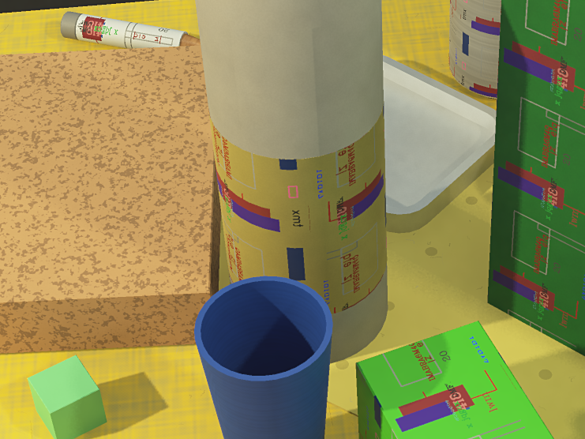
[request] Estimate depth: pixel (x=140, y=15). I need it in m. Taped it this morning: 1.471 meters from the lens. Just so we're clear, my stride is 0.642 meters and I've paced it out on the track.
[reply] 1.471
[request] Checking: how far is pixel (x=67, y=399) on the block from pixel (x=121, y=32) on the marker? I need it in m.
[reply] 0.438
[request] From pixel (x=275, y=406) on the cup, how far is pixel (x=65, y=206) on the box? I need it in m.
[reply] 0.311
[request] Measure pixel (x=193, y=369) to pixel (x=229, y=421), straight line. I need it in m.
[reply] 0.16
